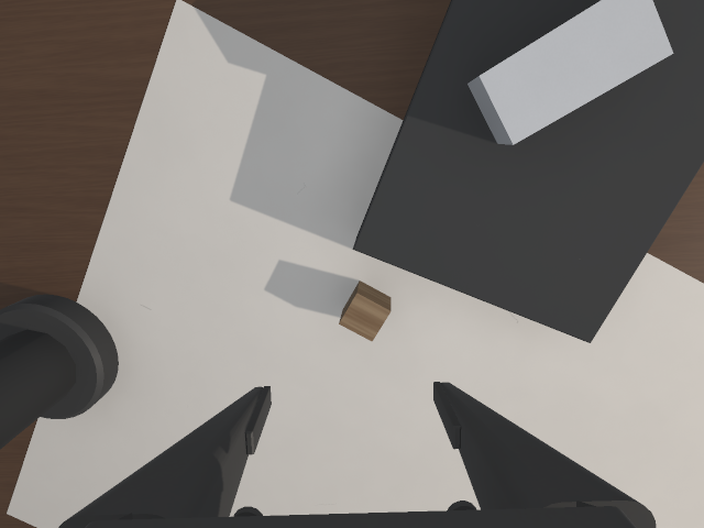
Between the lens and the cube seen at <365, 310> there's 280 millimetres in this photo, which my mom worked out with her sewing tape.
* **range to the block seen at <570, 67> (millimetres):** 191
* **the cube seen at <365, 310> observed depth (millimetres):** 280
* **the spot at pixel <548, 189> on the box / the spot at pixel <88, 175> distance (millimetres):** 293
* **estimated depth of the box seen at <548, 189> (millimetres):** 236
